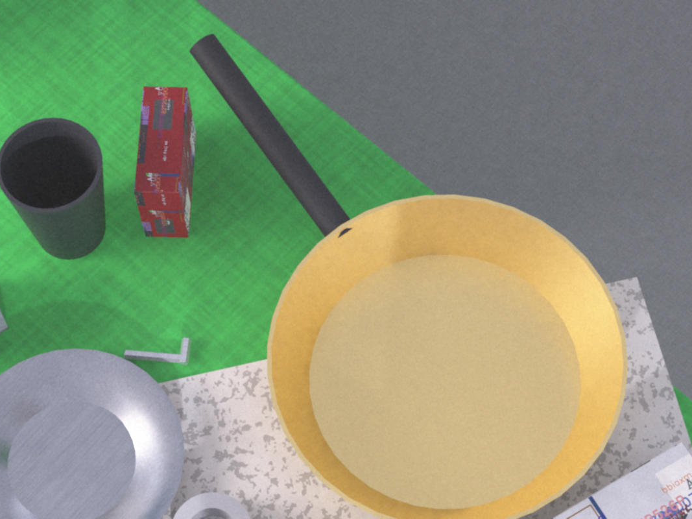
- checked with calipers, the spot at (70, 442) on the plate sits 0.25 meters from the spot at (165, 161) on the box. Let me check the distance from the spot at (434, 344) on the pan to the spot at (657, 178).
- 0.99 meters
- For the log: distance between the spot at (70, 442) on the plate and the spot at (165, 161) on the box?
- 0.25 meters
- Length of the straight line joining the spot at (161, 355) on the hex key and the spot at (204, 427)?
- 0.07 meters
